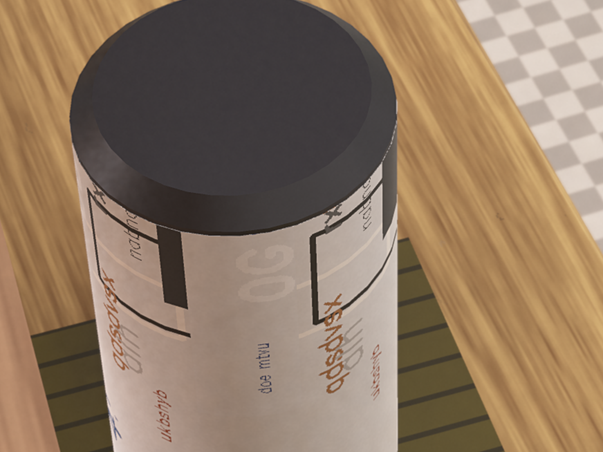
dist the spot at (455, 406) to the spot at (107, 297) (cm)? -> 12.8 cm
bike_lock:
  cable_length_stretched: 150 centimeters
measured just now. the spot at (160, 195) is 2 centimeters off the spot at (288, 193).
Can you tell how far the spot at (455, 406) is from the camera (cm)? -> 55.7 cm
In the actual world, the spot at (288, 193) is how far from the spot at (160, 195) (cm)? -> 2 cm
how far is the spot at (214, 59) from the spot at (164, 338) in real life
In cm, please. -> 4.7 cm
